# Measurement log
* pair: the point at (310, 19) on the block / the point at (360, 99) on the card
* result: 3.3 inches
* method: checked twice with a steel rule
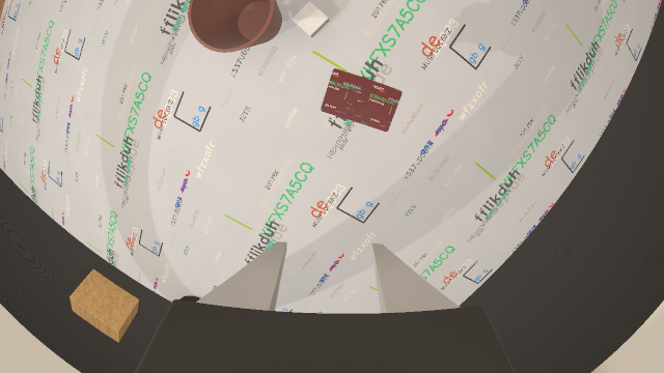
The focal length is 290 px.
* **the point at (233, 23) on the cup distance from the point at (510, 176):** 12.4 inches
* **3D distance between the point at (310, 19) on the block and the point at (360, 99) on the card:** 3.3 inches
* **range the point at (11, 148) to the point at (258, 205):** 18.3 inches
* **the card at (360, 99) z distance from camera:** 9.8 inches
